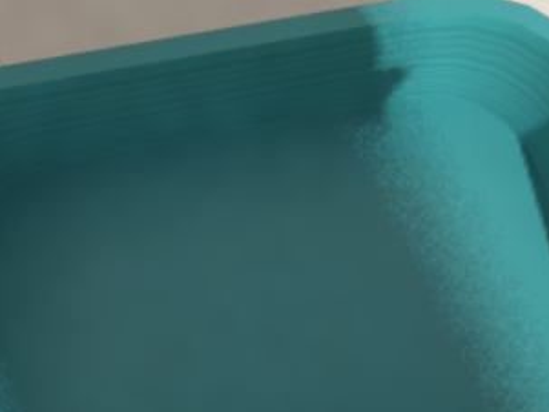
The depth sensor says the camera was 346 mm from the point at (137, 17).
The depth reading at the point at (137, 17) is 346 mm.
